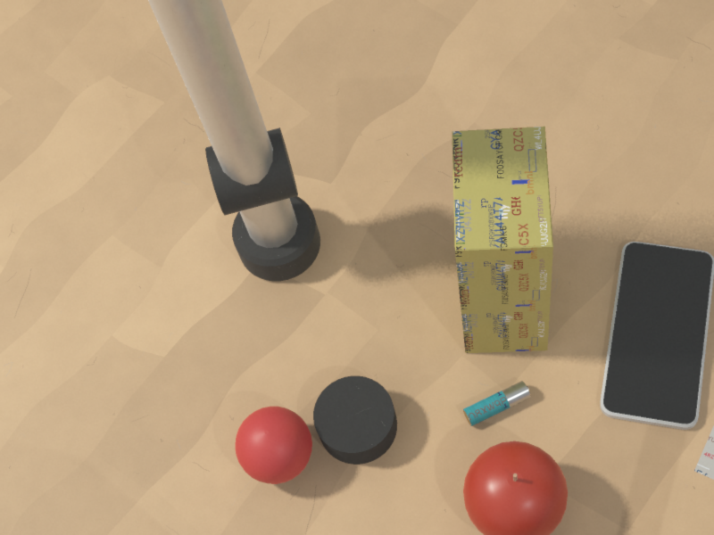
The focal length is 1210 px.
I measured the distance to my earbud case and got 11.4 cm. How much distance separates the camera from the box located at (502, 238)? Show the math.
True size ≈ 6.2 cm
Opposite edges: (455, 242), (552, 238)
Size in the image = √((552 − 455)² + (242 − 238)²) = 97 px
Distance = focal length × true size / size in the image = 1210 × 6.2 / 97 = 77.3 cm
